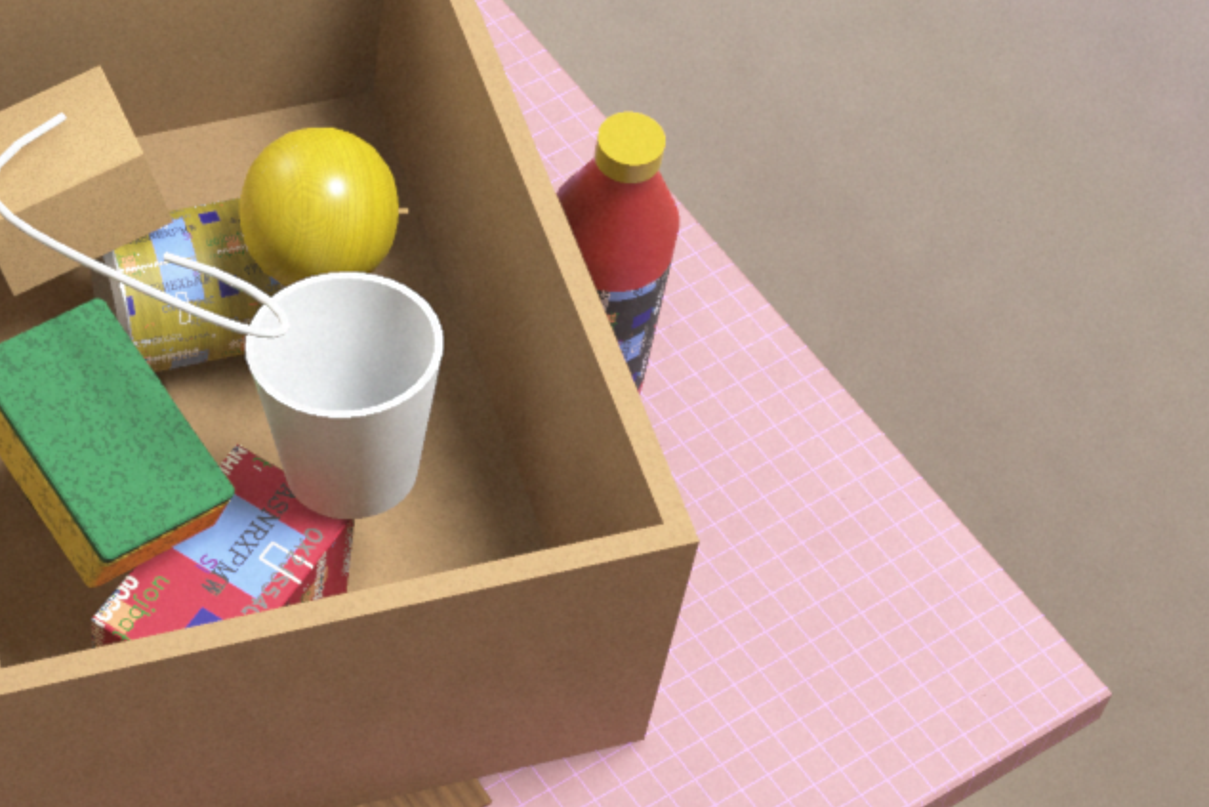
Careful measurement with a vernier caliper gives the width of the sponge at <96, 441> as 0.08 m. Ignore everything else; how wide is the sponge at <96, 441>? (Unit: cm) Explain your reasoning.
Real span = 8.0 cm, as given
So the width is 8.0 cm.
